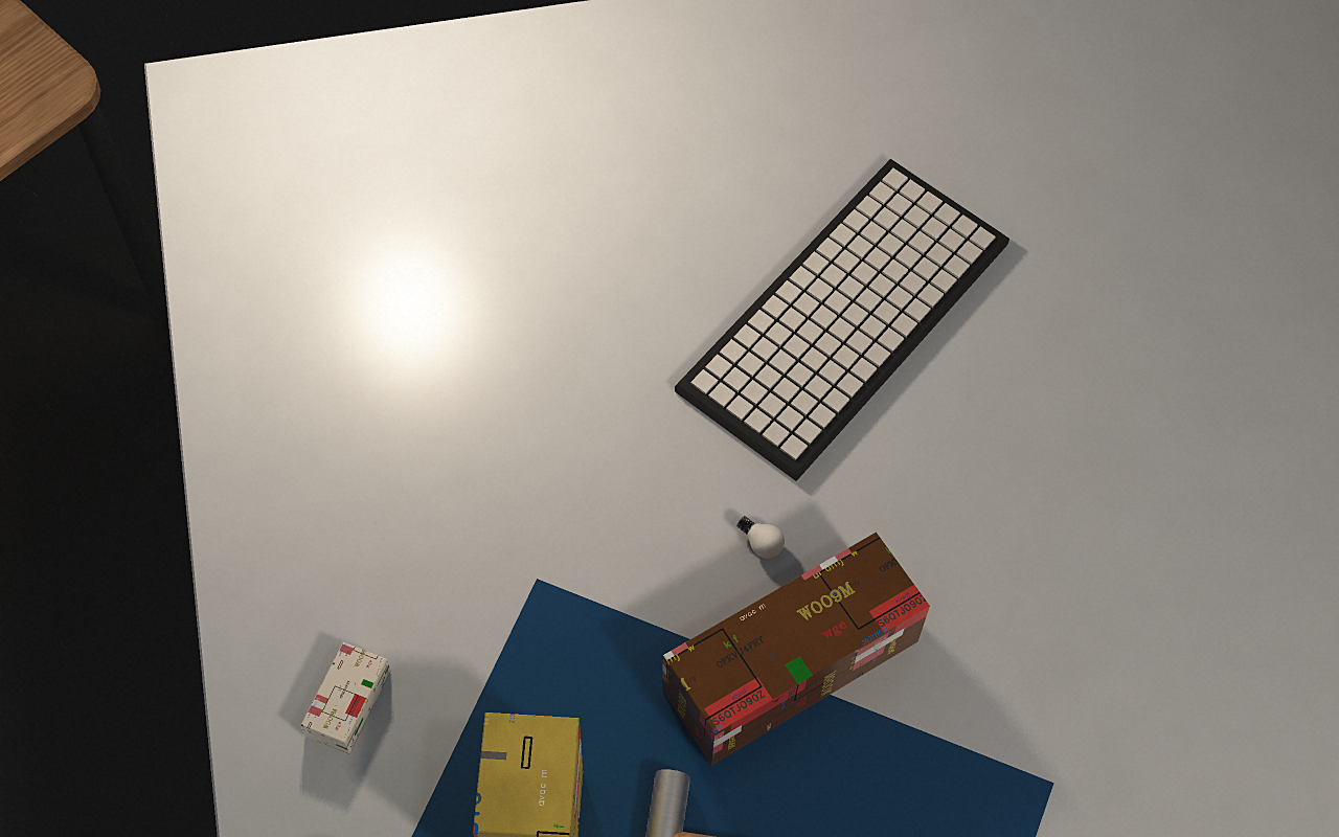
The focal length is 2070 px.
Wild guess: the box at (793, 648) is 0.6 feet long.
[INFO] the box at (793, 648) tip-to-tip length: 0.7 feet
